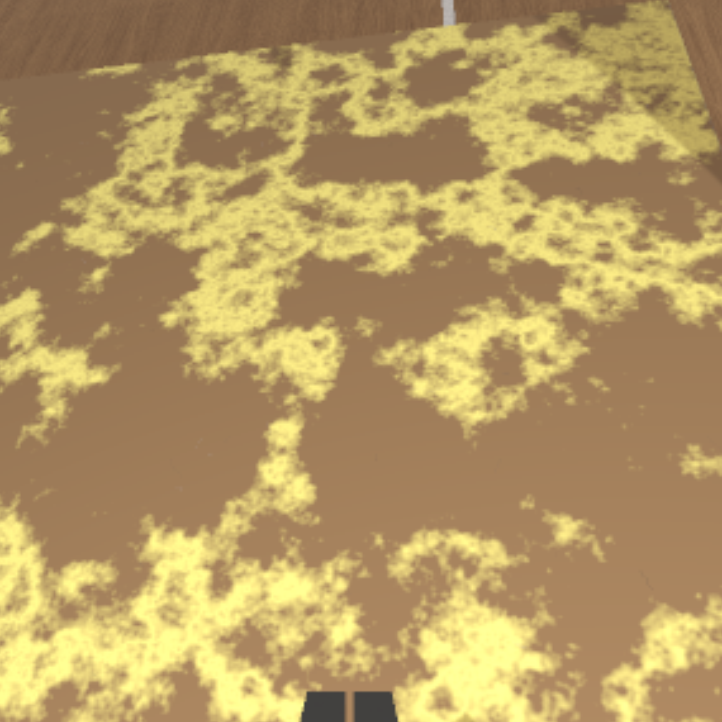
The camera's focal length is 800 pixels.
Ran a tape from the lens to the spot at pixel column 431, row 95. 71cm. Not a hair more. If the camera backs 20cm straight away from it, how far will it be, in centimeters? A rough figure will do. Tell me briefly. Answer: It works out to 91cm.
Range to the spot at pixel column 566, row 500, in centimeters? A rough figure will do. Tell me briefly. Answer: Depth: 43cm.
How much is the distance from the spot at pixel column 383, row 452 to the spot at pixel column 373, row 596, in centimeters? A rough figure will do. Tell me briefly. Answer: Straight line: 9cm.
